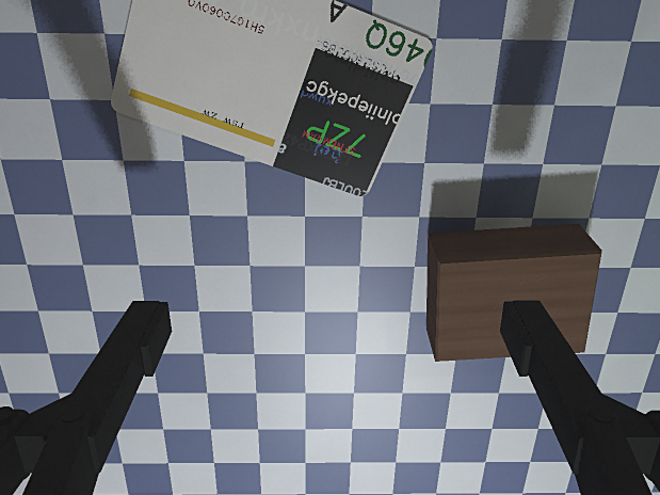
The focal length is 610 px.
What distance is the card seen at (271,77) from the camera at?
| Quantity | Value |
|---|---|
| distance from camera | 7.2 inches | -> 7.2 inches
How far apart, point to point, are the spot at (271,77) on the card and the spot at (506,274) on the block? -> 3.8 inches
